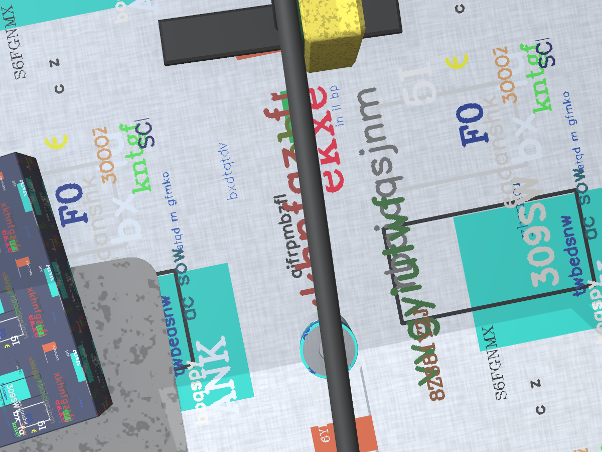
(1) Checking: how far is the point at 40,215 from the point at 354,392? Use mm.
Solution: about 238 mm
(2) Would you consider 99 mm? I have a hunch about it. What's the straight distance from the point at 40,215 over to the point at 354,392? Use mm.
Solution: about 238 mm
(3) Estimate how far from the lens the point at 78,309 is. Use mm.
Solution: about 895 mm
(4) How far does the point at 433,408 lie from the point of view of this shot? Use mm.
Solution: about 916 mm
